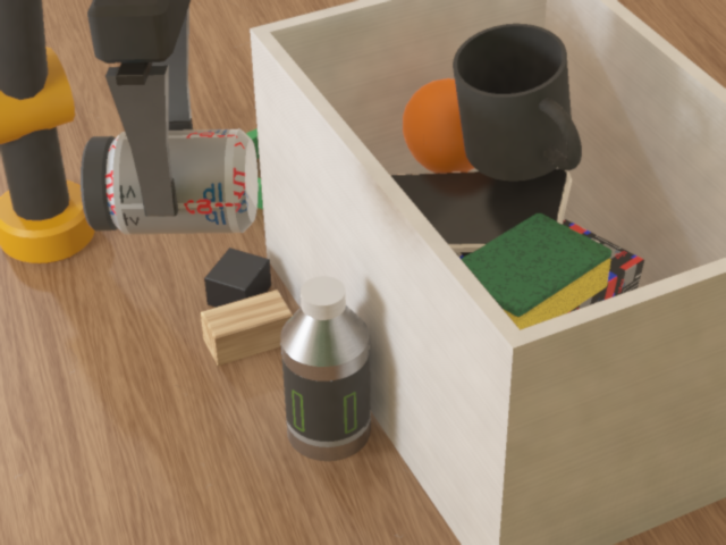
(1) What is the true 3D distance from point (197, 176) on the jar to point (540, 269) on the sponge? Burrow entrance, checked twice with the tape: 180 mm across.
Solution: Approximately 254 mm
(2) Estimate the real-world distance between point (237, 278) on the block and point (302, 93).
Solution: Approximately 200 mm
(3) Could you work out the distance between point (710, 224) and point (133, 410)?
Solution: Approximately 443 mm
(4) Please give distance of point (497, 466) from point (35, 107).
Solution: Approximately 480 mm
